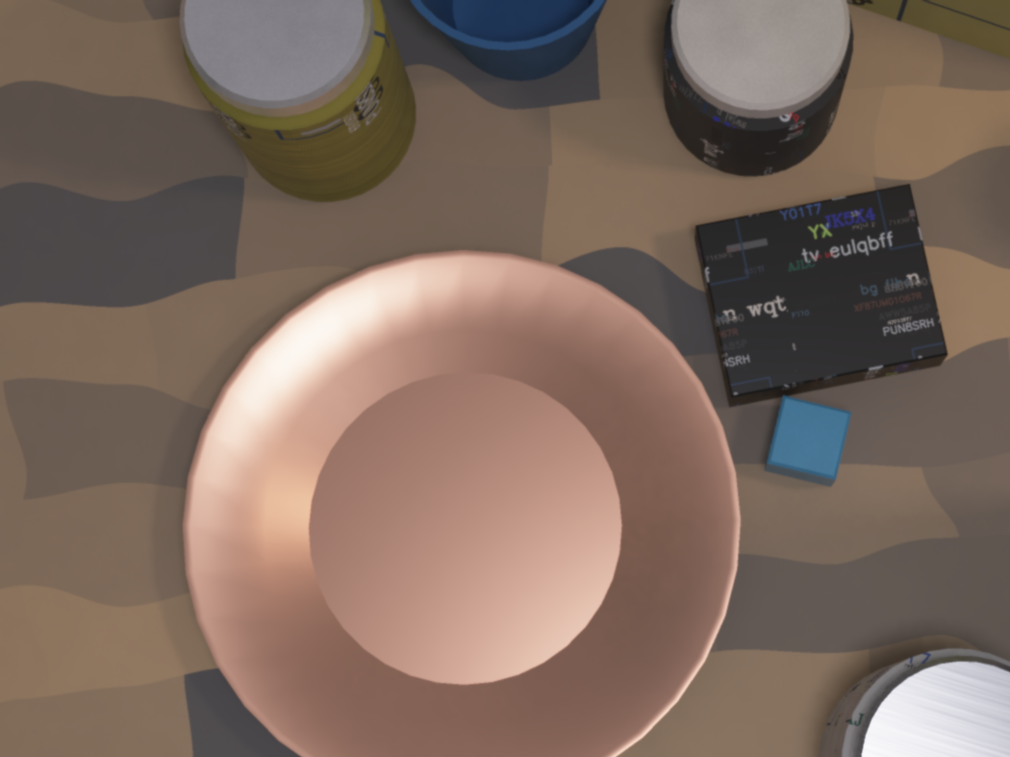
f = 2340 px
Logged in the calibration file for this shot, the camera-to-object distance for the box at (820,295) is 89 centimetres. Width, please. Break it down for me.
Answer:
Depth ≈ 89.0 cm (given)
Edge pixels: (710, 316), (929, 273)
Apparent size = √((929 - 710)² + (316 - 273)²) = 223 px
Actual size = depth × apparent size / focal length = 89.0 × 223 / 2340 = 8.5 cm
